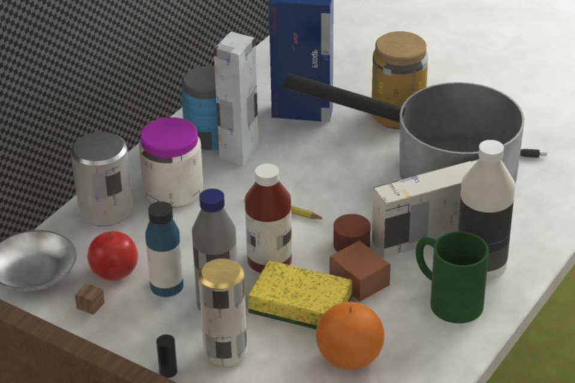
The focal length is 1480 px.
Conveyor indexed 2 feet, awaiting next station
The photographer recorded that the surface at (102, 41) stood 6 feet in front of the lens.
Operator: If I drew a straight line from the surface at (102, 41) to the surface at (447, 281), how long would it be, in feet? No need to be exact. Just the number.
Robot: 2
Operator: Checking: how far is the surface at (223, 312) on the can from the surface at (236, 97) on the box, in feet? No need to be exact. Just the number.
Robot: 1
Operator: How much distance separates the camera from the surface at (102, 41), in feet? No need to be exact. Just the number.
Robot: 6
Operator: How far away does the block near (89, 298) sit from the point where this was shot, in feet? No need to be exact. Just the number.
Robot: 5
